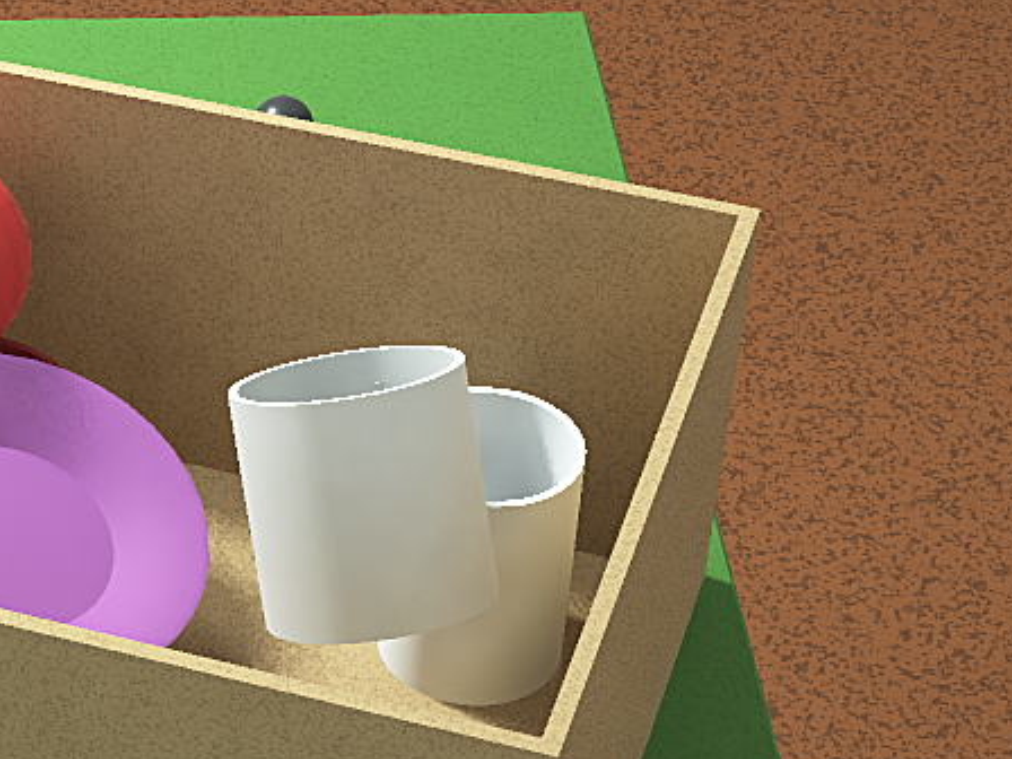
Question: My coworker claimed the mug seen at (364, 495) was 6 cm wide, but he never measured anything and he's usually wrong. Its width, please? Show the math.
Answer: Depth ~ 117.2 cm
Edges: (250, 514), (481, 477)
Size in pixels = sqrt((481 - 250)**2 + (514 - 477)**2) = 234 px
Focal length ~ 3560 px
Real size = depth * size in pixels / focal length = 117.2 * 234 / 3560 = 7.7 cm
